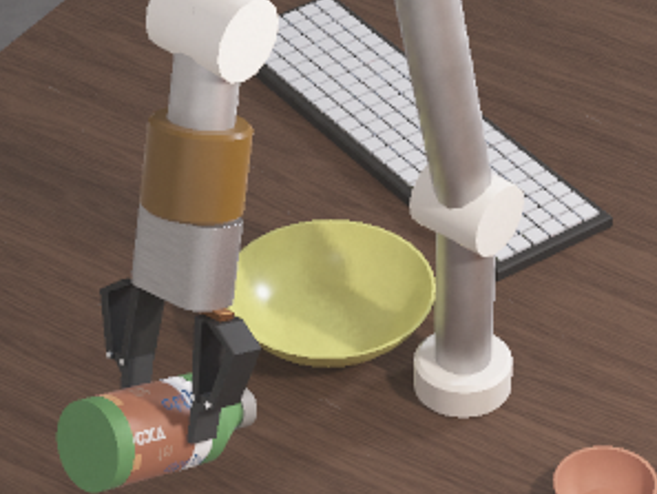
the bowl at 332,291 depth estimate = 2.48 m
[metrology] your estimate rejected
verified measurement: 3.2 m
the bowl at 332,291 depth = 3.2 m
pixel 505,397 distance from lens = 3.06 m
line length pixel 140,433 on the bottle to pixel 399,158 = 0.86 m
